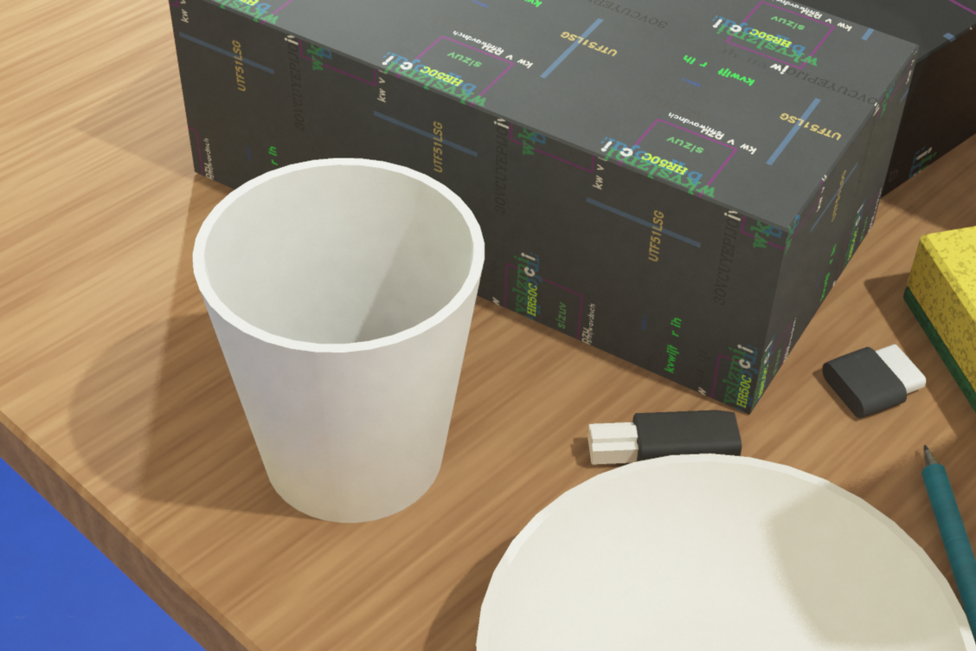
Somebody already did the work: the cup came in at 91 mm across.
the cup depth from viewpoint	593 mm
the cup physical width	91 mm
